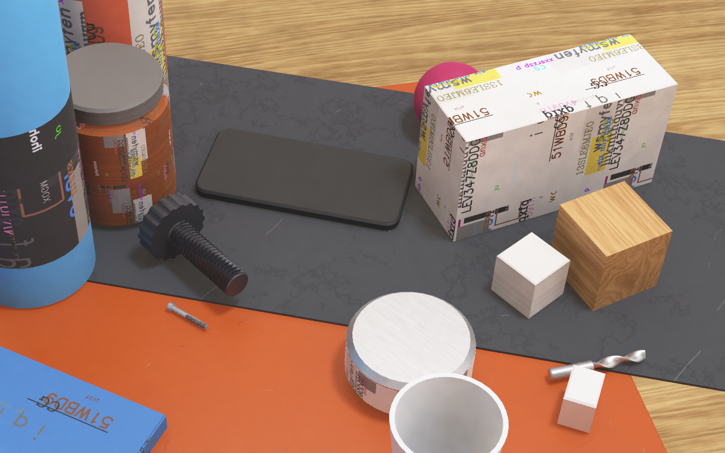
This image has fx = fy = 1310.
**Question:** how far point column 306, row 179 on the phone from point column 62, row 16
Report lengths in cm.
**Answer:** 21.4

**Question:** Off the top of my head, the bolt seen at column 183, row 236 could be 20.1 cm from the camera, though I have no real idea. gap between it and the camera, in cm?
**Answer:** 90.8

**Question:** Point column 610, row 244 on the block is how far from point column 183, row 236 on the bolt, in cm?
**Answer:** 29.4

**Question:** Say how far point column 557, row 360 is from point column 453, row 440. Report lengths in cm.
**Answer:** 12.8

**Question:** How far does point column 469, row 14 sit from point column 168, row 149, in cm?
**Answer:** 139.9

